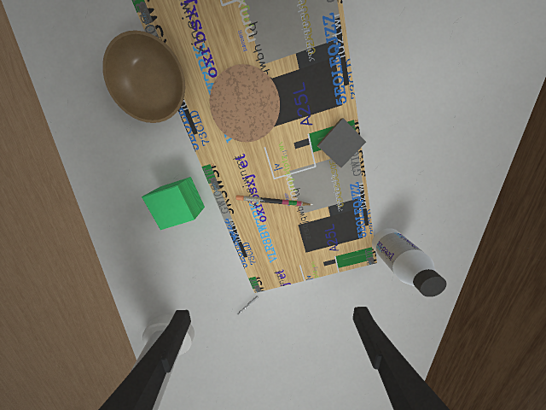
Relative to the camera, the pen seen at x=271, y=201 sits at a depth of 30 centimeters.
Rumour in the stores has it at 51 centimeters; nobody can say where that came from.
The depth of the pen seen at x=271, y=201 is 30 centimeters.
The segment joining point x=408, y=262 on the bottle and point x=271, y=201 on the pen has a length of 19 centimeters.
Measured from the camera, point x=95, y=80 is 25 centimeters away.
